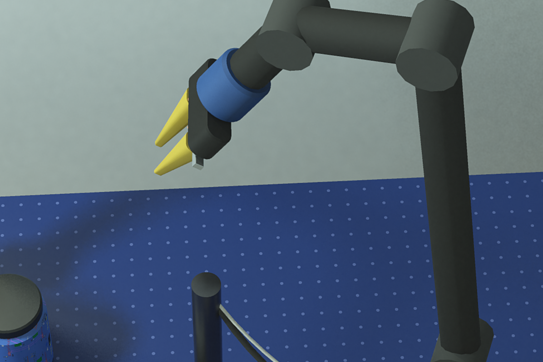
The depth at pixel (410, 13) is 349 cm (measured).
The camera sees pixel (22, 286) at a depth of 286 cm.
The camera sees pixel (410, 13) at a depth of 349 cm.
